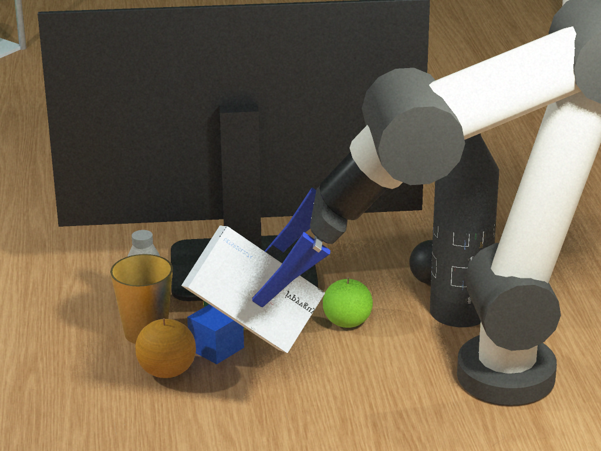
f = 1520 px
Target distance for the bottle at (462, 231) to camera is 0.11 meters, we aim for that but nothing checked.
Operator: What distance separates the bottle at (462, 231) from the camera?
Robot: around 2.11 meters
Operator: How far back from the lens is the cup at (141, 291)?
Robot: around 2.1 meters
